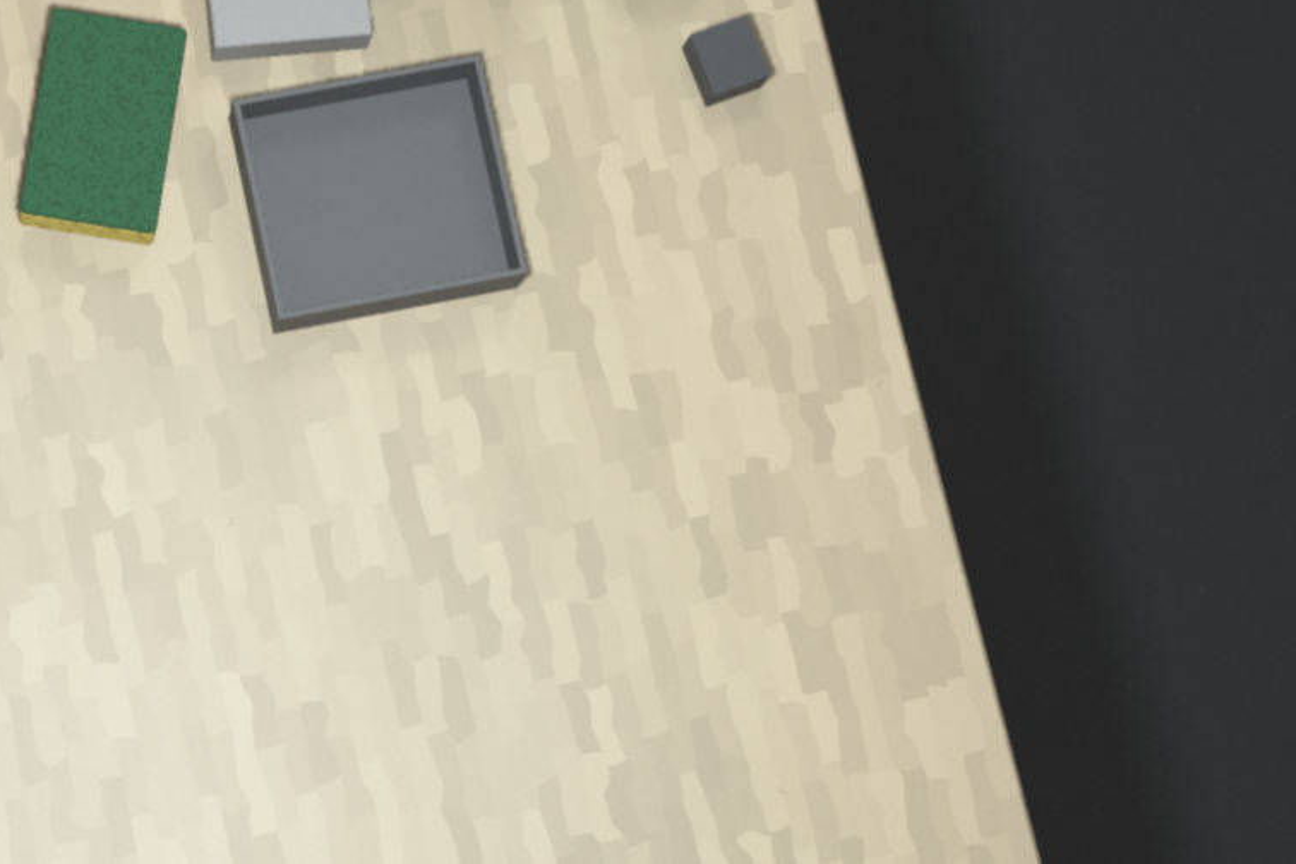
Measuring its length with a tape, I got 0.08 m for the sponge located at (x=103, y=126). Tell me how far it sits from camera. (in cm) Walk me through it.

Physical span ≈ 8.0 cm (given)
Opposite edges: (85, 233), (120, 20)
Span in the image = sqrt((120 - 85)^2 + (233 - 20)^2) = 216 px
Focal length ≈ 4770 px
Depth = focal length * physical span / span in the image = 4770 * 8.0 / 216 = 176.7 cm
